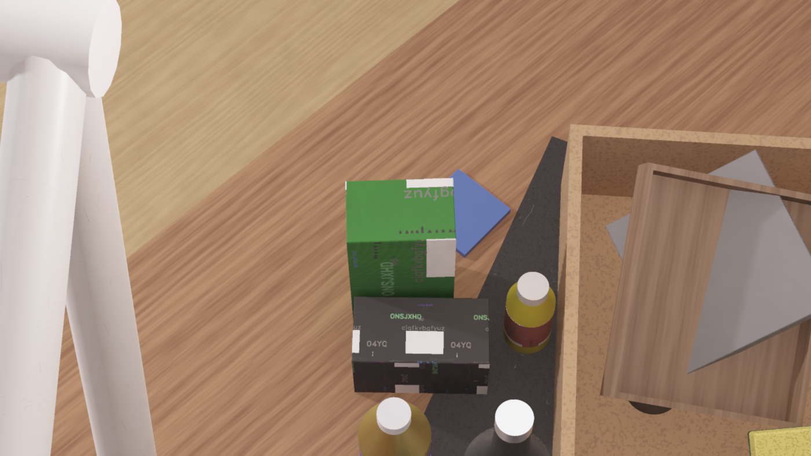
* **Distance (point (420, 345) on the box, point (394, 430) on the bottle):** 0.15 m
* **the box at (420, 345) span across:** 0.13 m
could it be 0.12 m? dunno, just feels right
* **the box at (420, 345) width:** 0.13 m
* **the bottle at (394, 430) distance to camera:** 1.41 m
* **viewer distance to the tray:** 1.5 m
